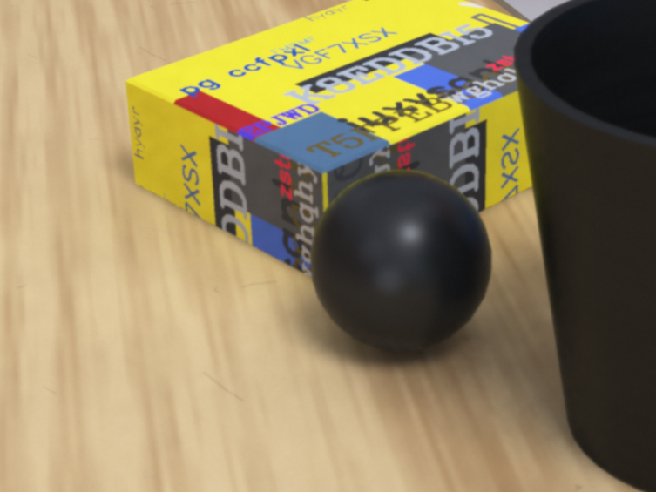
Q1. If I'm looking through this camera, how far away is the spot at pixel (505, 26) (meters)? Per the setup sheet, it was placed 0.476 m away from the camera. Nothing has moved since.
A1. 0.476 m

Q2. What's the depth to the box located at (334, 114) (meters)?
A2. approximately 0.427 m

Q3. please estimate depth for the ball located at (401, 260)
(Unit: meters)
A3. approximately 0.363 m

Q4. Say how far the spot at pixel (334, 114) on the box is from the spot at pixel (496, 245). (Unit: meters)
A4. approximately 0.053 m

